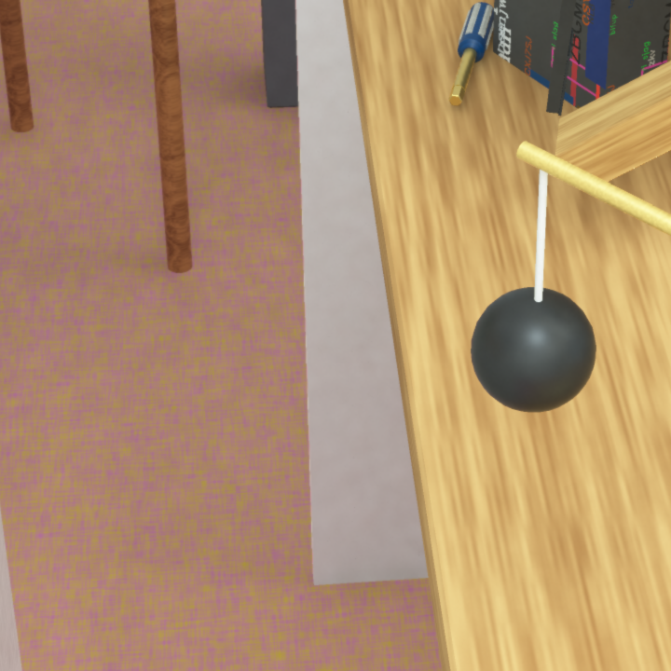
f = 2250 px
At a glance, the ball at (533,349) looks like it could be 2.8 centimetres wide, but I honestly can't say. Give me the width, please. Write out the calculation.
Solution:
Depth ≈ 70.3 cm
Endpoints: (471, 349), (595, 349)
Apparent span = 595 - 471 = 124 px
Real span = depth × apparent span / focal length = 70.3 × 124 / 2250 = 3.9 cm
